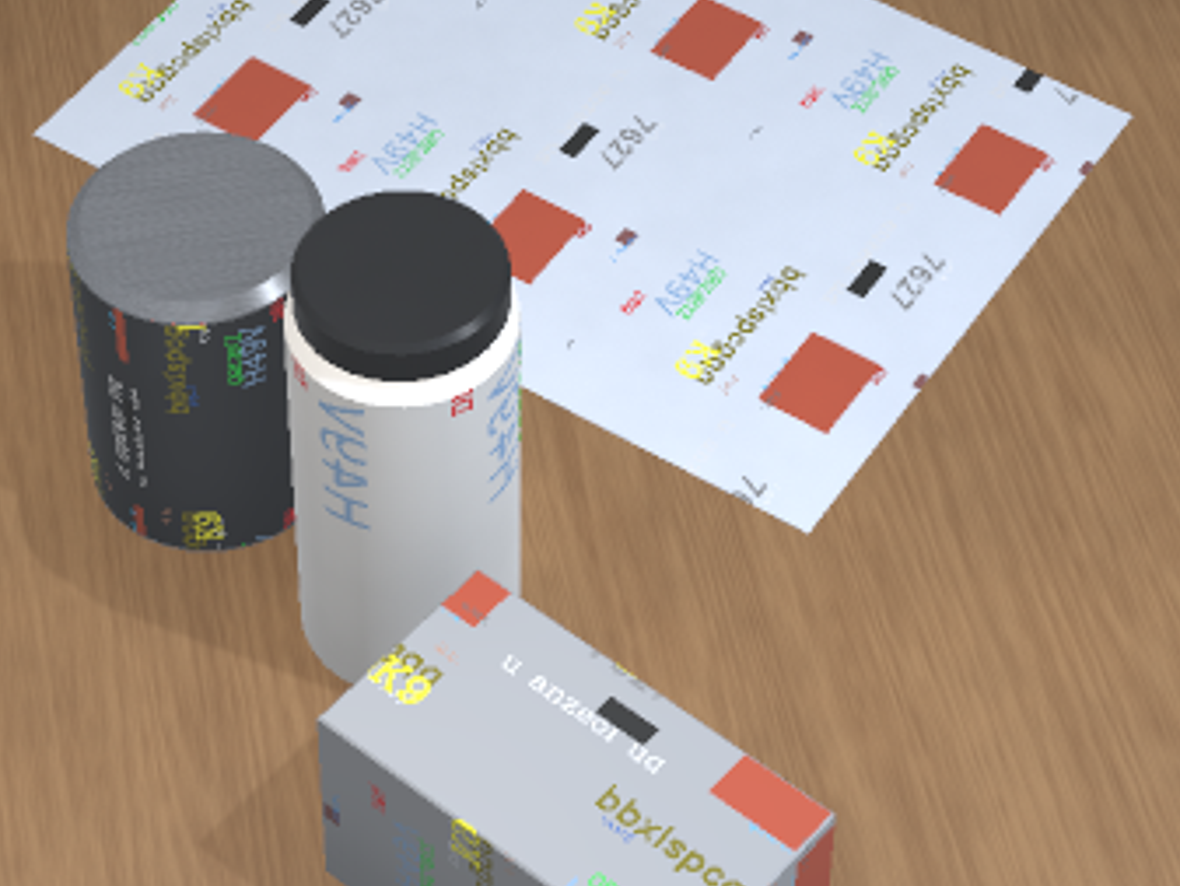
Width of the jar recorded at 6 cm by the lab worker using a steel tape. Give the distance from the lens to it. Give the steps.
Physical size = 6.0 cm (from the question)
Endpoints: (292, 435), (519, 435)
Size in pixels = 519 − 292 = 227 px
Focal length ≈ 3940 px
Distance from the camera = focal length × physical size ÷ size in pixels = 3940 × 6.0 ÷ 227 = 104.1 cm
